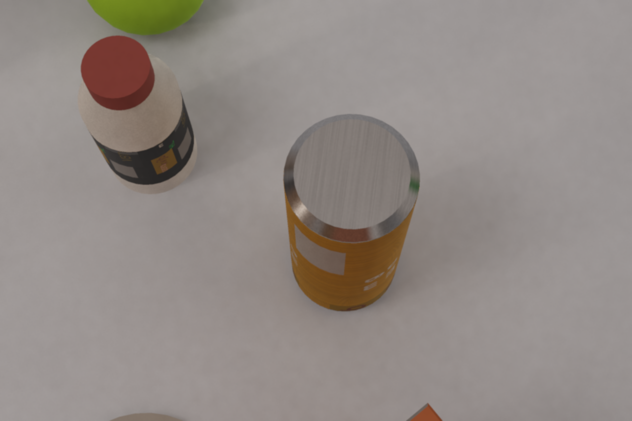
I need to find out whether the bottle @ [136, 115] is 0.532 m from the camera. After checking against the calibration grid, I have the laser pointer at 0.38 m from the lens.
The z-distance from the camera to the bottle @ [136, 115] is 0.445 m.
